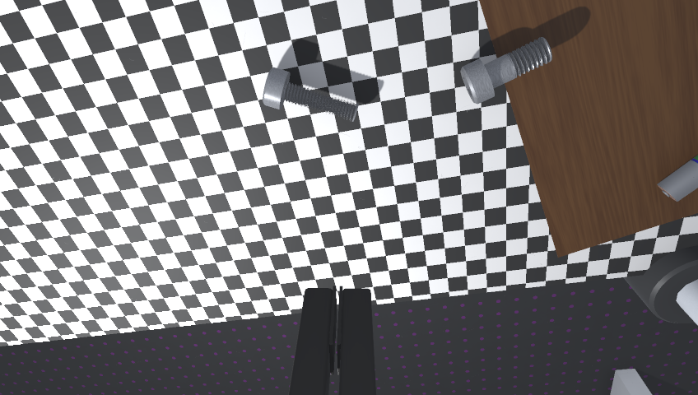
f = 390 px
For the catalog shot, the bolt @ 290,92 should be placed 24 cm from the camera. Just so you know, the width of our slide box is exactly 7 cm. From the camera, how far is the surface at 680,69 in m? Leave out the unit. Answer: 0.302
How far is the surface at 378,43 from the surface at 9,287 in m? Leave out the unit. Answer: 0.505
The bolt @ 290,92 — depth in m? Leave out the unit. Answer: 0.306
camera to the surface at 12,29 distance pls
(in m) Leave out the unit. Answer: 0.31
